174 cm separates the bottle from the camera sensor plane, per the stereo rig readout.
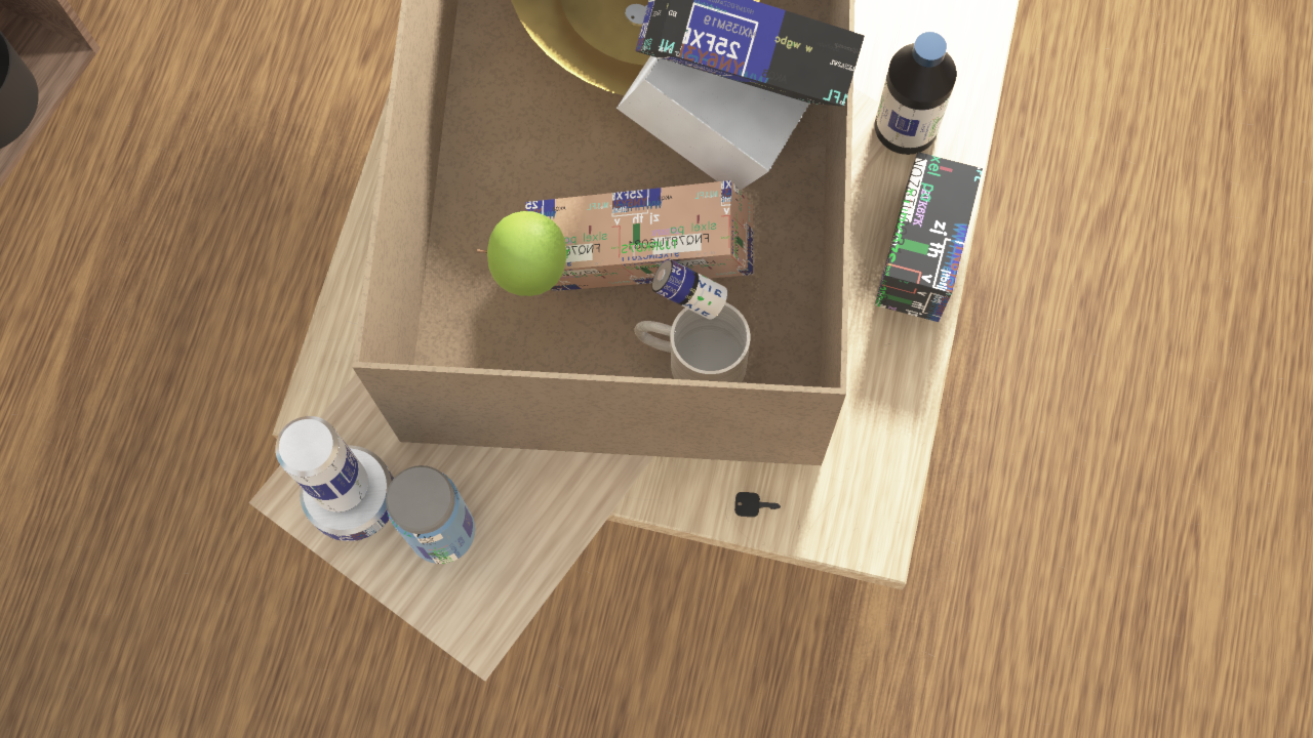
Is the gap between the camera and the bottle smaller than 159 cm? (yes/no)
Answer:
no
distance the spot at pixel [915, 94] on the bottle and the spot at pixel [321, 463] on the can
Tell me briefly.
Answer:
Straight line: 80 cm.
